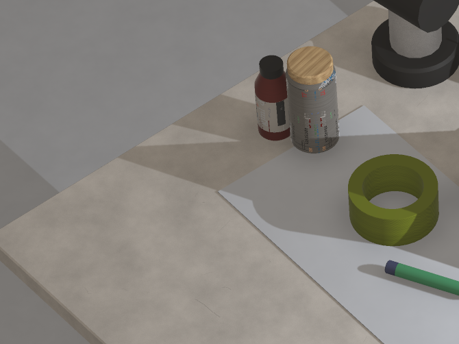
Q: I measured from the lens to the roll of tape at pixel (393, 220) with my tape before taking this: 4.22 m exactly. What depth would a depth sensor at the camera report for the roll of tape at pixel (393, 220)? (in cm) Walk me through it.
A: Depth: about 422.0 cm (as stated)
Answer: 422.0 cm
